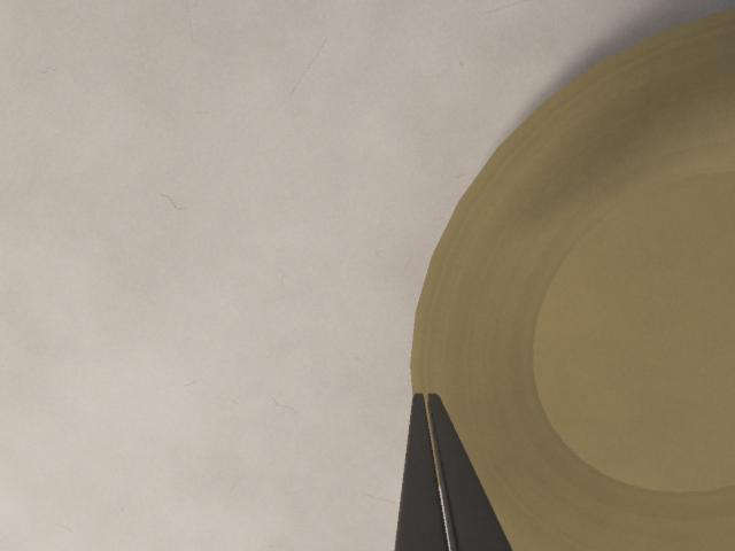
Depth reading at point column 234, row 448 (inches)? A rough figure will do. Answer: approx. 7 inches
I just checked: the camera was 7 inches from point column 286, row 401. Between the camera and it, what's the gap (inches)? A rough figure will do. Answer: 7 inches
